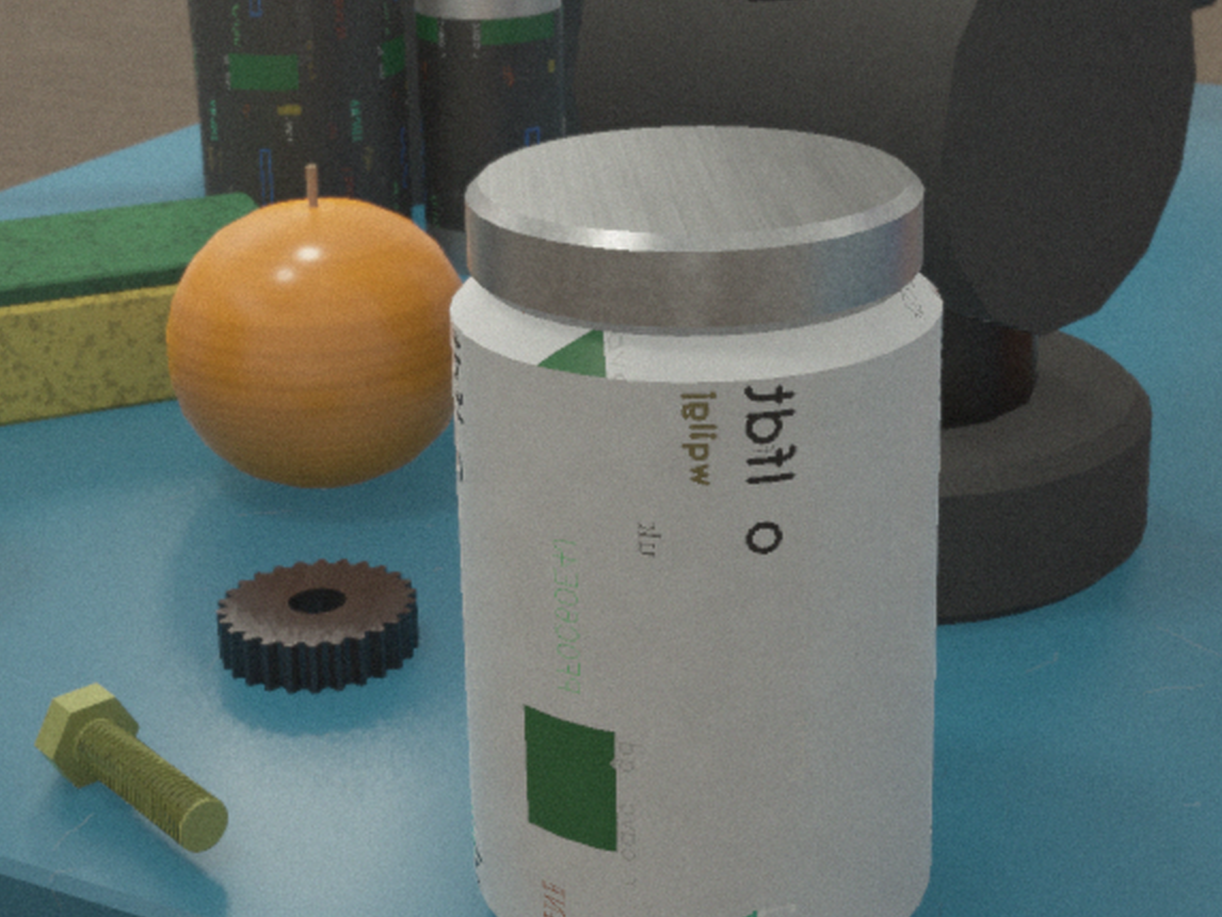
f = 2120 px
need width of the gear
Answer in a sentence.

The width across the gear works out to 0.04 meters.

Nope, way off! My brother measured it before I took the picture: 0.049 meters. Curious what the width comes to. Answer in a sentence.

Measured across, the gear comes to 0.049 meters.

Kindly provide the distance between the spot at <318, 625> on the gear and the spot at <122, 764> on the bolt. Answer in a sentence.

The 3D distance between the spot at <318, 625> on the gear and the spot at <122, 764> on the bolt comes to 0.075 meters.

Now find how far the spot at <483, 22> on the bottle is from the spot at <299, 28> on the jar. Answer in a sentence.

Taking depth into account, the spot at <299, 28> on the jar and the spot at <483, 22> on the bottle are 0.072 meters apart.

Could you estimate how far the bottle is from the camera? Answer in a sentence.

Measured from the camera, the bottle is 0.818 meters away.

